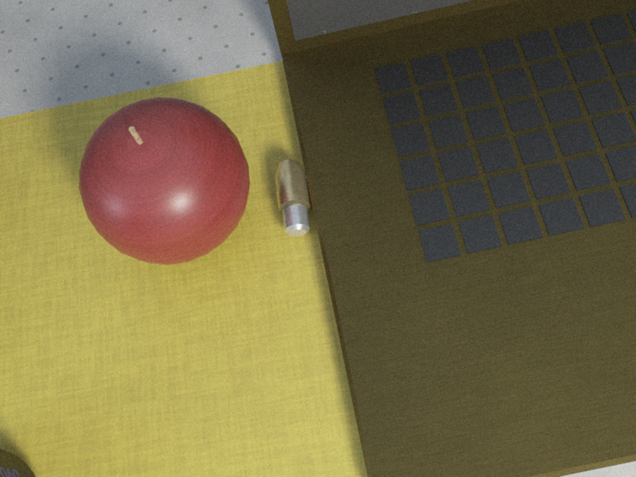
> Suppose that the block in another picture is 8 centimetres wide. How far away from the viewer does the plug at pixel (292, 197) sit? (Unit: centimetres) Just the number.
34.1
